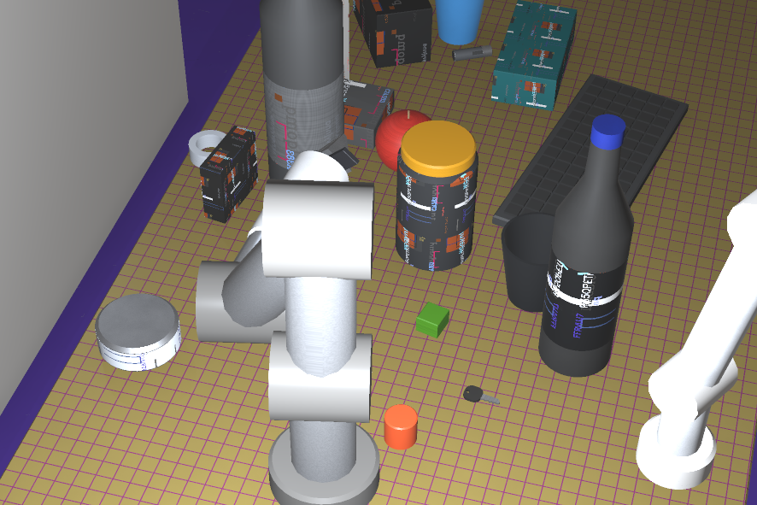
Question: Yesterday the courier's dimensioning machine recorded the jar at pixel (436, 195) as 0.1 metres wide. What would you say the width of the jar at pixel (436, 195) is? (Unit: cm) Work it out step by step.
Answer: Actual span = 10.0 cm (from the question)
No estimate is needed, so the answer is 10.0 cm.
